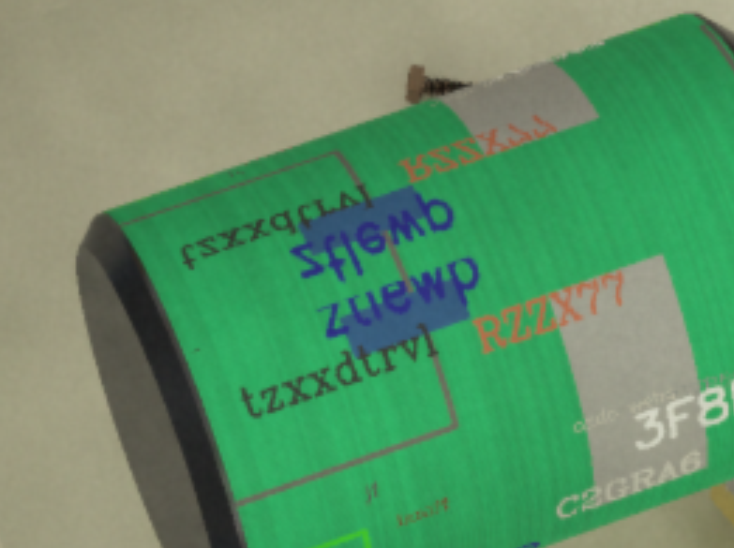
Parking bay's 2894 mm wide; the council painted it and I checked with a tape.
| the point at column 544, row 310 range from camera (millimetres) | 862 |
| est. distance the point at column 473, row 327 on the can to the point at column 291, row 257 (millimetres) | 30 |
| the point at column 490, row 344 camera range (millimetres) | 860 |
